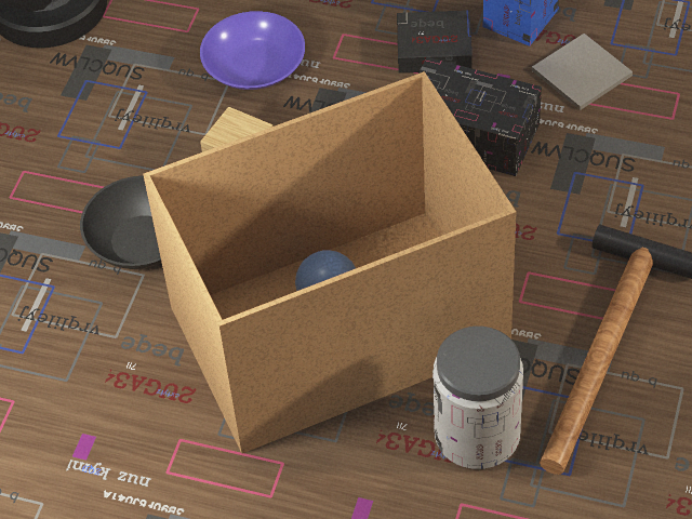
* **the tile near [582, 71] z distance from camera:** 2.13 metres
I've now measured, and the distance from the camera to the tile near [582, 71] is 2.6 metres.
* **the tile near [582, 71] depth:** 2.6 metres
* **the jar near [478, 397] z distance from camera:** 2.1 metres
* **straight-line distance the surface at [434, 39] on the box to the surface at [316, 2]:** 0.21 metres
